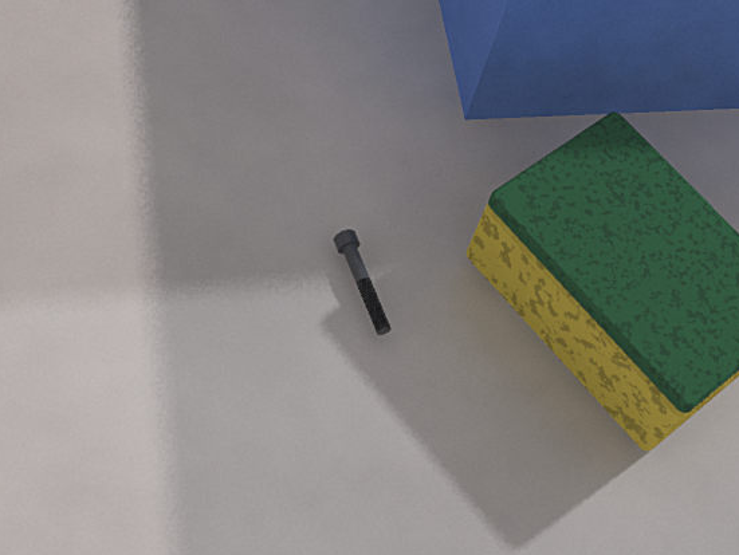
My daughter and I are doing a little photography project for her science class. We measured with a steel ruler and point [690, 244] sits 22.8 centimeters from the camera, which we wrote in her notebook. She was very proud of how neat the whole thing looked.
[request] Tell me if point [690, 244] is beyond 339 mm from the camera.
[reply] Nope.
